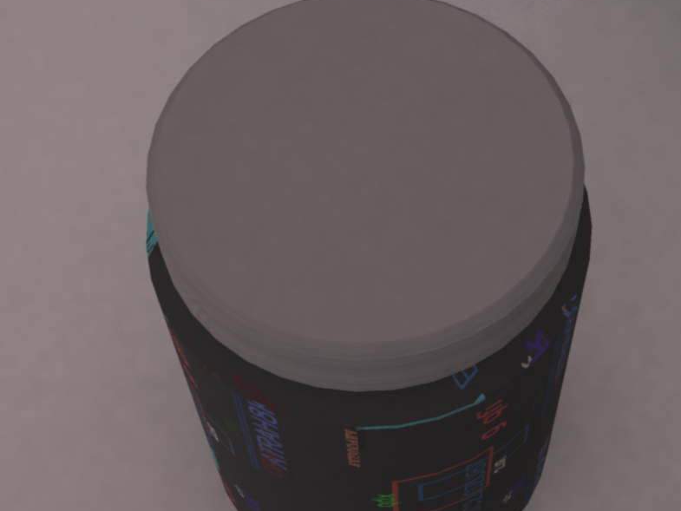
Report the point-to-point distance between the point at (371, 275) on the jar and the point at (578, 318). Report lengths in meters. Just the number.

0.13

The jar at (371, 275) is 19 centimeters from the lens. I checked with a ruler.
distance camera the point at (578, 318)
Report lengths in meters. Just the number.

0.299

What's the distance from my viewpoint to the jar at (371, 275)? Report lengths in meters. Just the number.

0.19

